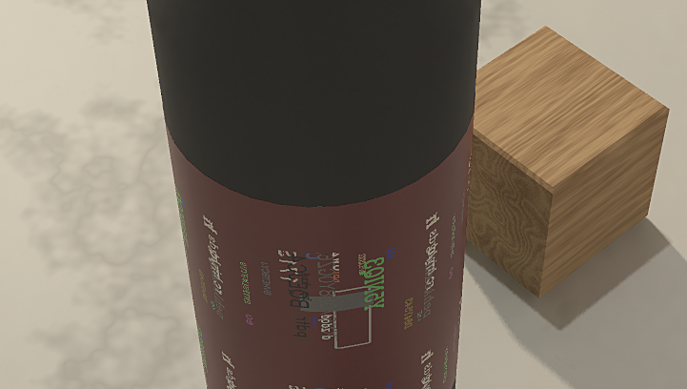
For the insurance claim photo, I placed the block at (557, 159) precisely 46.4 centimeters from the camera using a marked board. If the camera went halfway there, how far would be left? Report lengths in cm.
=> 23.2
